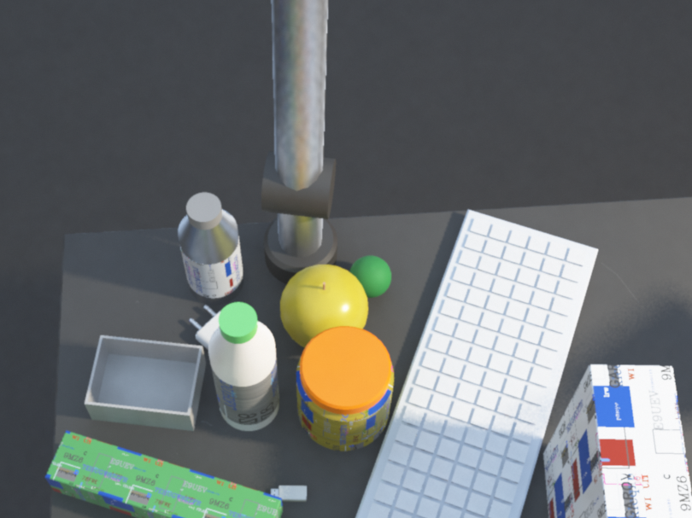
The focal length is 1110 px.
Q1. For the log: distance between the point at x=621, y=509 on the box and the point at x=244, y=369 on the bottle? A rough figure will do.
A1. about 0.3 m

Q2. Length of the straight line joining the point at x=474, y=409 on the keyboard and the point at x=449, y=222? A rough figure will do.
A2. about 0.2 m

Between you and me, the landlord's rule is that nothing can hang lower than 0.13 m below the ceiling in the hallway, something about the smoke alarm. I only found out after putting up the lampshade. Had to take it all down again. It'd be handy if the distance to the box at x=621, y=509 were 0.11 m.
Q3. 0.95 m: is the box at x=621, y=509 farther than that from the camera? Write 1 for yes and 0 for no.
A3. 0

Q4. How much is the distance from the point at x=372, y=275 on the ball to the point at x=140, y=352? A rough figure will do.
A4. about 0.22 m

